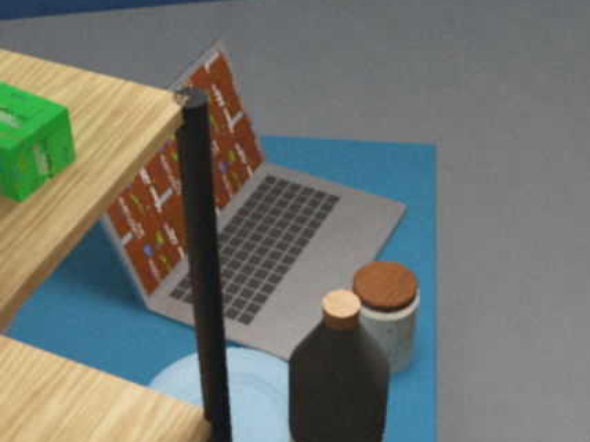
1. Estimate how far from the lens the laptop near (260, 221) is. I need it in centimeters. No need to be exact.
I'd say 136 cm.
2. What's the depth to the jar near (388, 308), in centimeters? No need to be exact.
111 cm.
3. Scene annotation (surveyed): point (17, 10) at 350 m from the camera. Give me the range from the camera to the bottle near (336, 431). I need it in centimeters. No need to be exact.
I'd say 87 cm.
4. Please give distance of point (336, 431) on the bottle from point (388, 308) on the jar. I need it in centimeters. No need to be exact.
That's roughly 26 cm.
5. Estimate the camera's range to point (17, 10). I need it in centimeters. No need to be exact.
350 m can't be right. It looks like about 350 cm.
